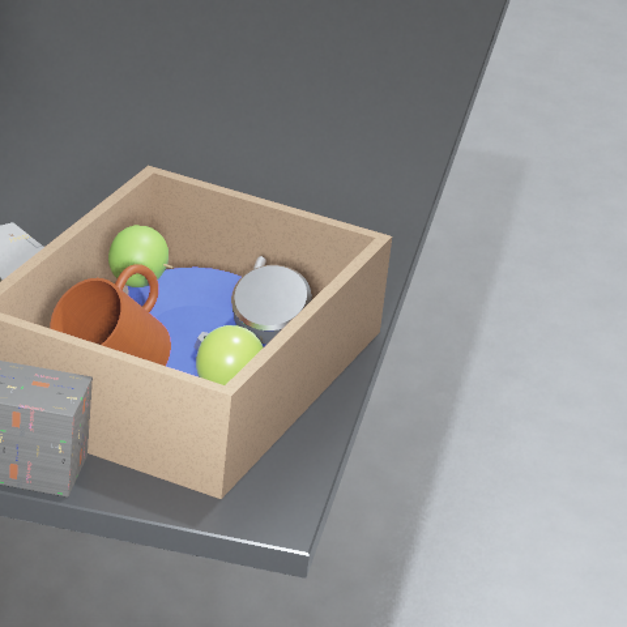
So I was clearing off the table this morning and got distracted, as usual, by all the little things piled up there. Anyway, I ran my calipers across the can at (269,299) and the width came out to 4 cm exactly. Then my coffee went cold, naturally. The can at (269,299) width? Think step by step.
True span ~ 4.0 cm, as given
So the width is 4.0 cm.
